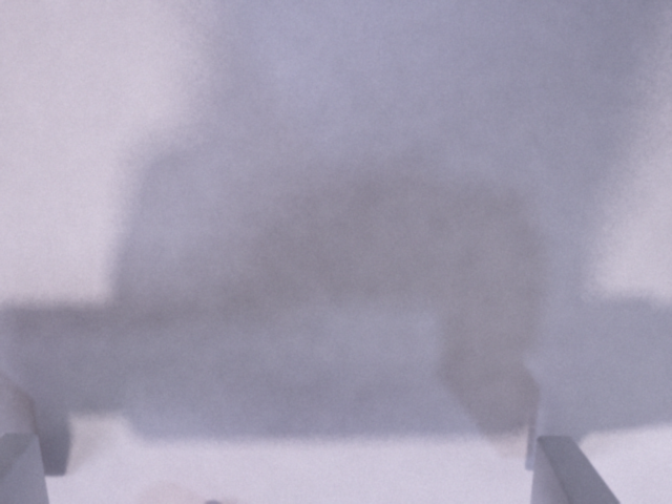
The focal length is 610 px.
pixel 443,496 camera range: 122 mm.
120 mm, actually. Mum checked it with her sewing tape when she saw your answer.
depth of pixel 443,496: 120 mm.
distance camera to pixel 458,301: 108 mm.
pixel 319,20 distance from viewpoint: 93 mm.
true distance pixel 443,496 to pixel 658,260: 59 mm.
